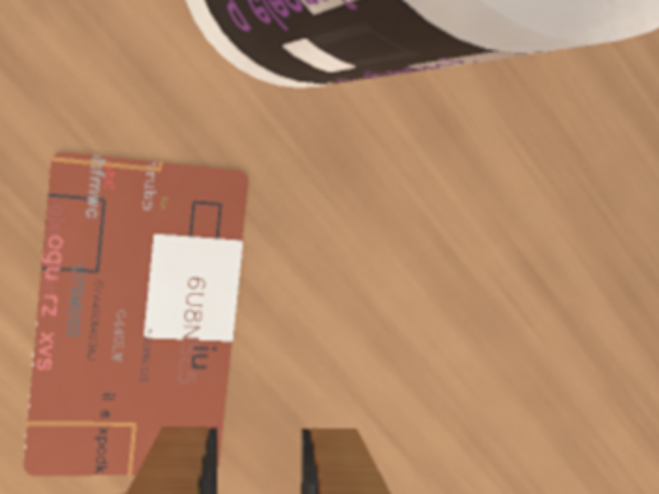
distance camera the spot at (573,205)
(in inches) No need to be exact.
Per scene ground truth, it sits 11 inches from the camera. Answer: 11 inches
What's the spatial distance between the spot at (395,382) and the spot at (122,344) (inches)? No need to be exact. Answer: roughly 3 inches
